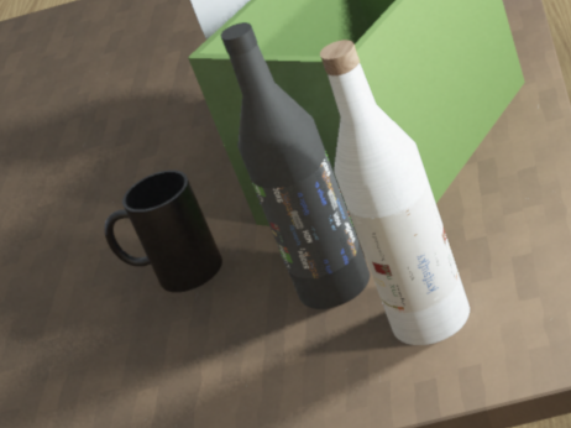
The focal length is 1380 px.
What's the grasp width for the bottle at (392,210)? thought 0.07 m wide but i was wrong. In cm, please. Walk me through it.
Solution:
Distance from the camera ≈ 121.6 cm
Opposite edges: (346, 205), (425, 179)
Apparent size = √((425 − 346)² + (205 − 179)²) = 83 px
Actual size = distance from the camera × apparent size / focal length = 121.6 × 83 / 1380 = 7.3 cm
